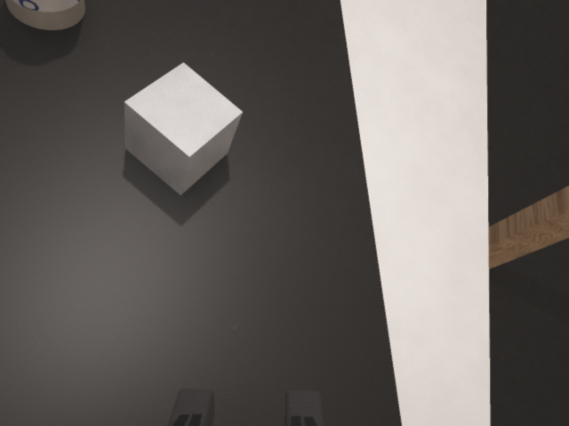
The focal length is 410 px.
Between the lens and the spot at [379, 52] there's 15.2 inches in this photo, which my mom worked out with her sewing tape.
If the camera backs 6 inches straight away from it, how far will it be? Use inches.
21.2

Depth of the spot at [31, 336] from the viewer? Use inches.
8

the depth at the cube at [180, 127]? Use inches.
8.9

